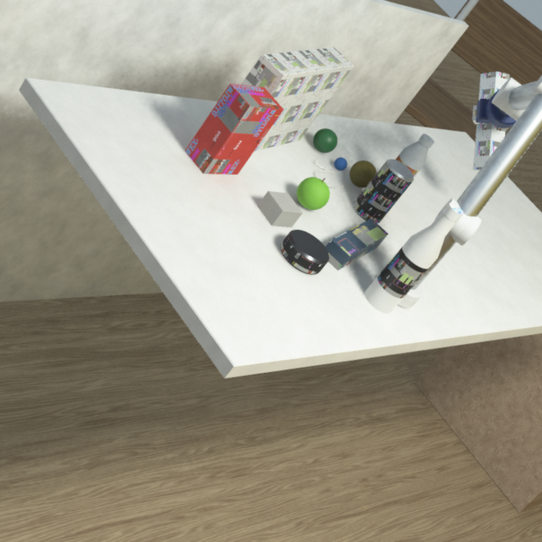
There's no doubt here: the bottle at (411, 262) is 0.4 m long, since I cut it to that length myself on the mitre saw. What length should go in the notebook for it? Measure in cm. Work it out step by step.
Real size ≈ 40.0 cm, as given
No estimate is needed, so the answer is 40.0 cm.
